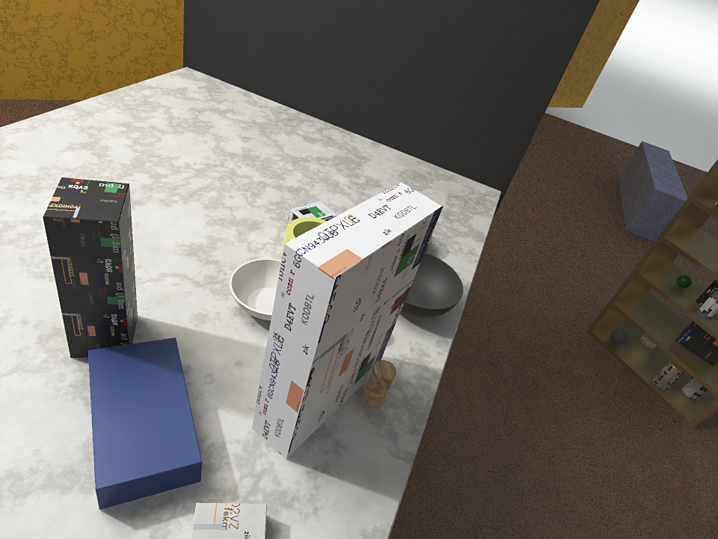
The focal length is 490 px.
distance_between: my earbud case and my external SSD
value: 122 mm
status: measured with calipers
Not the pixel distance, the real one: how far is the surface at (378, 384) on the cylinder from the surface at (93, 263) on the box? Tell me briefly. My estimate is 357 mm.
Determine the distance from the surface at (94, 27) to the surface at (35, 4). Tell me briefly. It comes to 260 mm.
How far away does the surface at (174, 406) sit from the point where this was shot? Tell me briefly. About 545 mm.
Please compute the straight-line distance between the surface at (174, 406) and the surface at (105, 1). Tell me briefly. Approximately 2693 mm.
